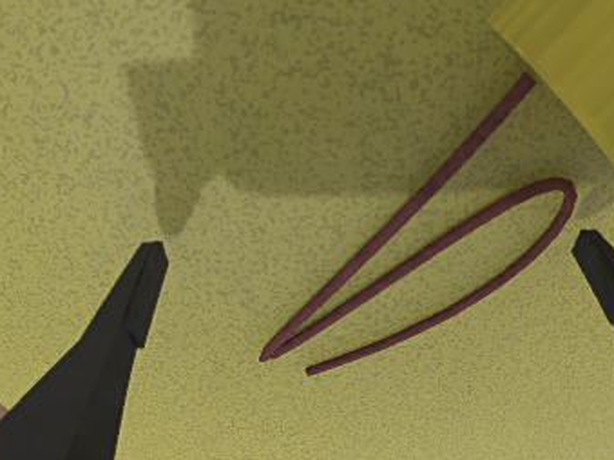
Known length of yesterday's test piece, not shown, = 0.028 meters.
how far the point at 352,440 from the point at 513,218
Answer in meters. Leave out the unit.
0.14

